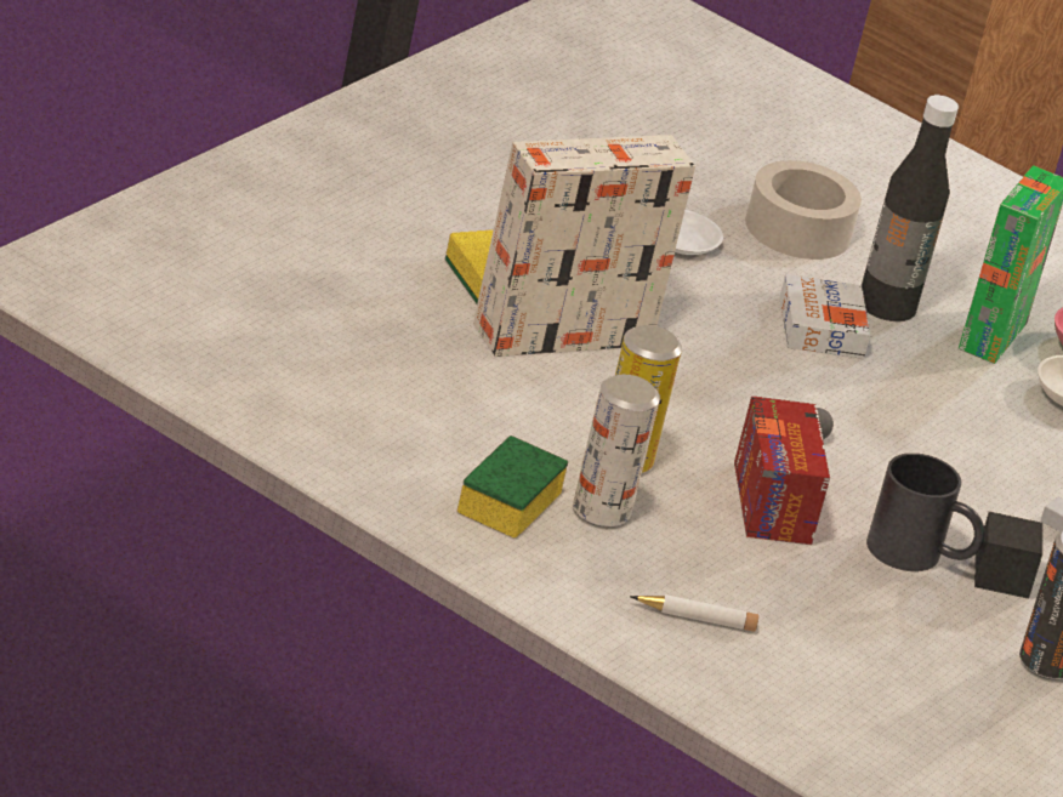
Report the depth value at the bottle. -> Looks like 4.22 metres.
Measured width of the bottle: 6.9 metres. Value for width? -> Roughly 0.06 metres. The 6.9 metres figure must have the wrong number or unit.
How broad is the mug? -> My estimate is 0.1 metres.
